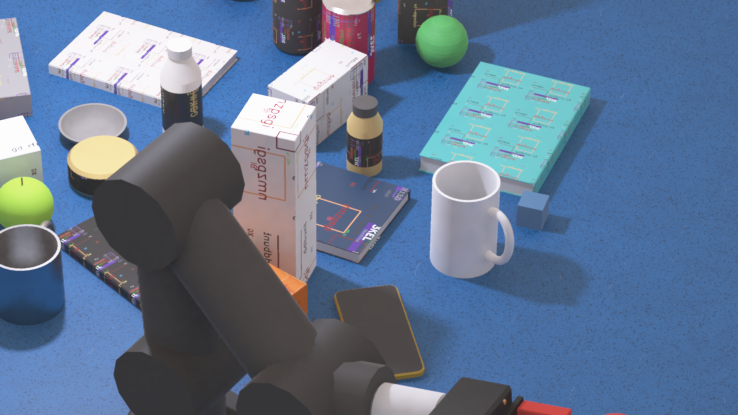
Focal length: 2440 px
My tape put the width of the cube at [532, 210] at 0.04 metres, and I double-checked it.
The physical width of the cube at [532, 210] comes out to 0.04 metres.
